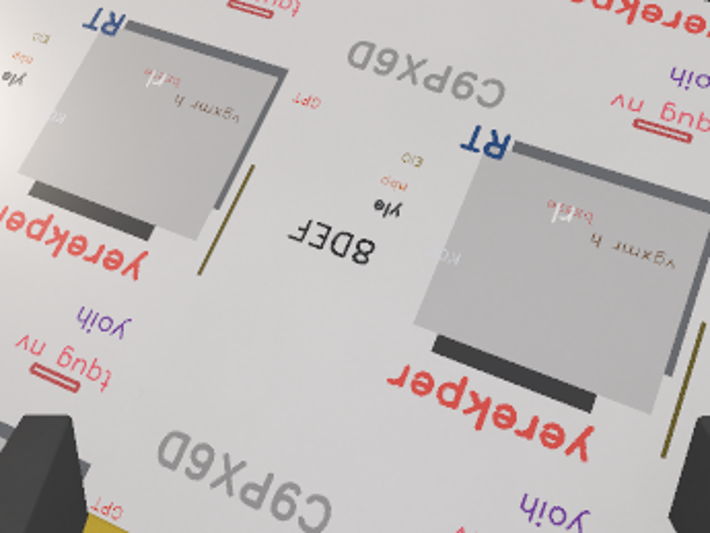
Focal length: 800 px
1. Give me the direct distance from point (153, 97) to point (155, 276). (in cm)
around 3.4 centimeters
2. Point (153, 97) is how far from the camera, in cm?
around 14.2 centimeters
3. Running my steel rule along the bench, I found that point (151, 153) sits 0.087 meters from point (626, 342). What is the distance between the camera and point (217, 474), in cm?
around 12.3 centimeters
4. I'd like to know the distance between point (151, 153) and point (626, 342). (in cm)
8.7 centimeters
